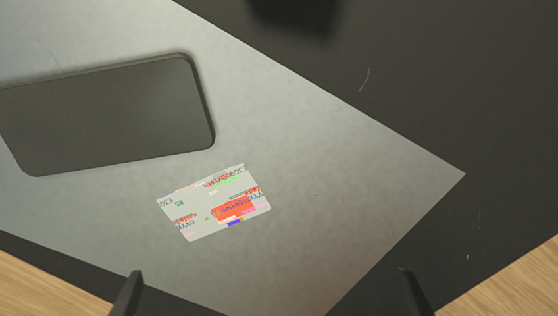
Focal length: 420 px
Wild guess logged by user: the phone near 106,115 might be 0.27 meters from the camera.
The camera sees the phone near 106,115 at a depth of 0.31 meters.
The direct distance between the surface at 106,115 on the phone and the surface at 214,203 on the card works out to 0.11 meters.
